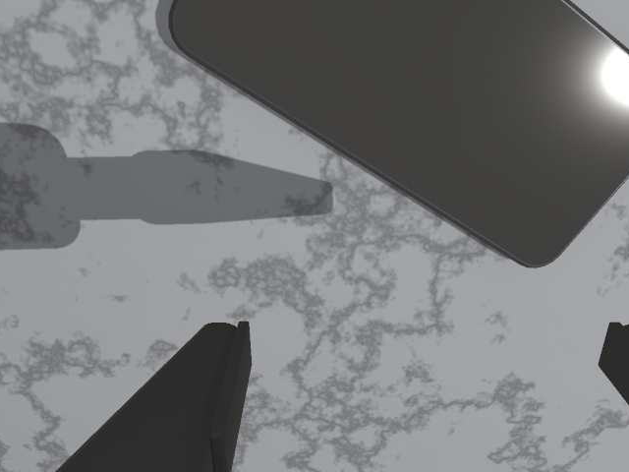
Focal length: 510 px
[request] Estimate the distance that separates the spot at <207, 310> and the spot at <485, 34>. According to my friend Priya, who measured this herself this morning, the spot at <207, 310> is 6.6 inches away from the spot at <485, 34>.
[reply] 6.6 inches
